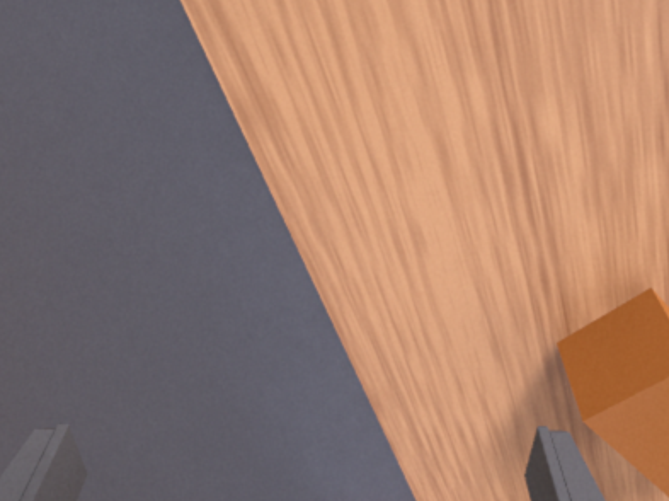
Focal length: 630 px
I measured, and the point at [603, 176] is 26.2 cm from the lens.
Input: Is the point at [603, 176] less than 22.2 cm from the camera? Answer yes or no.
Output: No.
